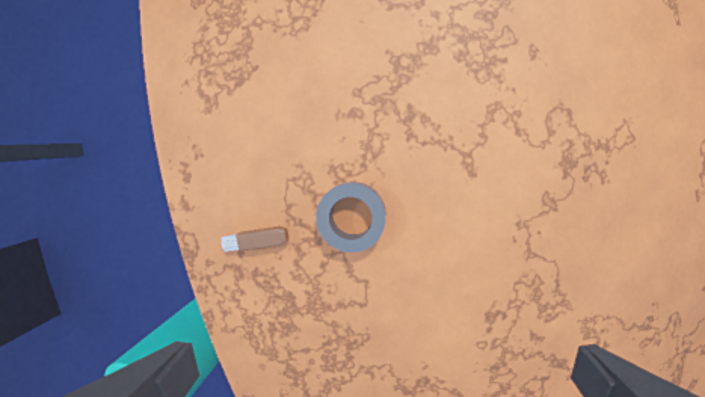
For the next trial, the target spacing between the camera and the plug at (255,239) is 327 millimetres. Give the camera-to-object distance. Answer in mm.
293

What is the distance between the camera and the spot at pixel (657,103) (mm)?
254

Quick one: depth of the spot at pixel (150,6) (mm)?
294

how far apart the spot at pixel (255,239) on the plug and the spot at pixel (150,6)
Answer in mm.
241

